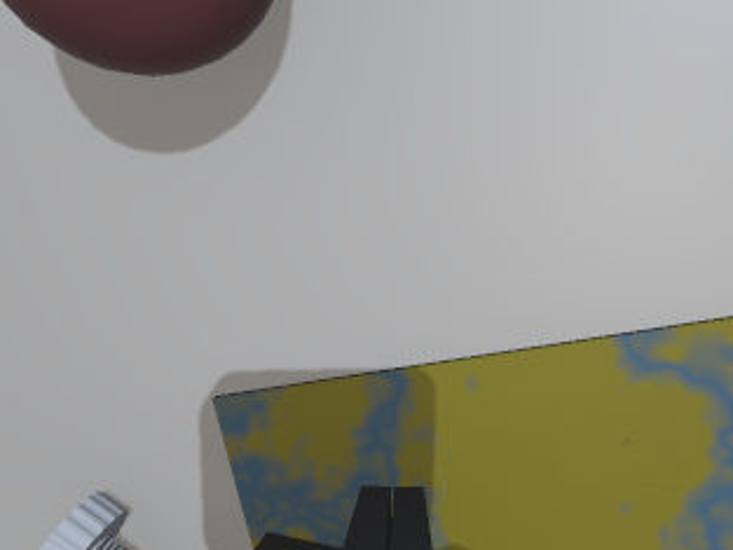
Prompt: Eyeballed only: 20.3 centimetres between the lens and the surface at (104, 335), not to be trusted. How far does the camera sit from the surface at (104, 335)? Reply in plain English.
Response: Depth: 18.8 centimetres.

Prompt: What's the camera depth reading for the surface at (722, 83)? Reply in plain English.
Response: It's roughly 13.8 centimetres from the lens.

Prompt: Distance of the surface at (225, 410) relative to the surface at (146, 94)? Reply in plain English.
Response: The distance is about 8.1 centimetres.

